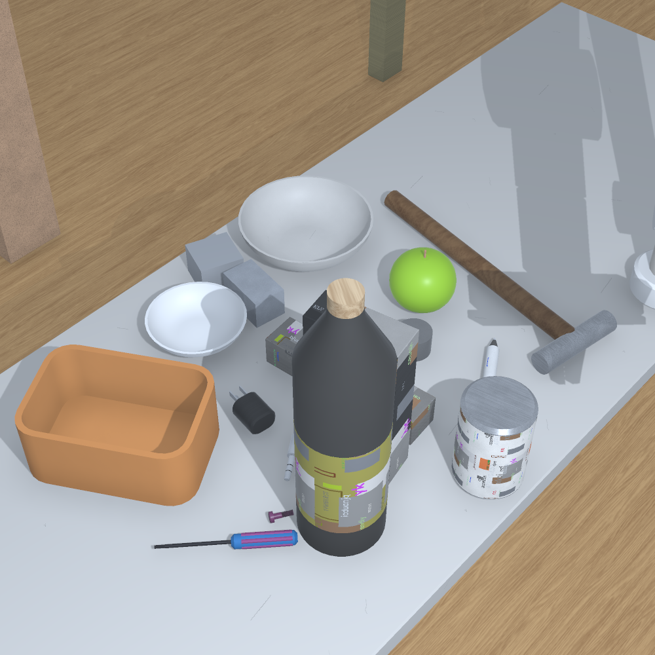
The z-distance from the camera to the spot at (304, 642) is 98.8 cm.
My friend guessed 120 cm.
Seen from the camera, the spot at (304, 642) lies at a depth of 98.8 cm.
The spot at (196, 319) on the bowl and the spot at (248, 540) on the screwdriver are 31.7 cm apart.
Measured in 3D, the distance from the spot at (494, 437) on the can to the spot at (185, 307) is 42.7 cm.
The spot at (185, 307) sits 127.5 cm from the camera.
